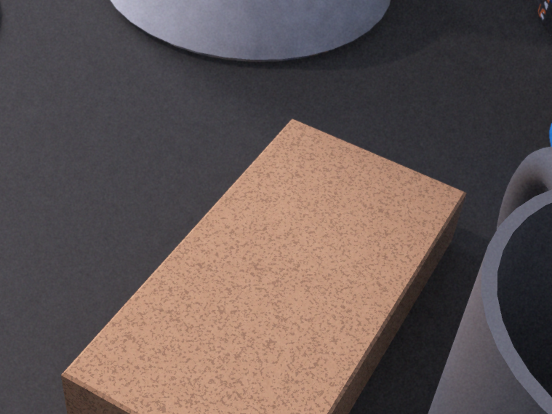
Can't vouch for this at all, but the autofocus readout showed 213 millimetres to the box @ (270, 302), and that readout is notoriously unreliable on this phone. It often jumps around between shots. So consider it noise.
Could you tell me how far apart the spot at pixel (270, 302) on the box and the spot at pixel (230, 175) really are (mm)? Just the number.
76
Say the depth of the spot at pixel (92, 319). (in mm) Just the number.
260
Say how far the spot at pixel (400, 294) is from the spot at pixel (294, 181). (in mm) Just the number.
50
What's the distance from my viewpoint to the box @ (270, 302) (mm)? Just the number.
240
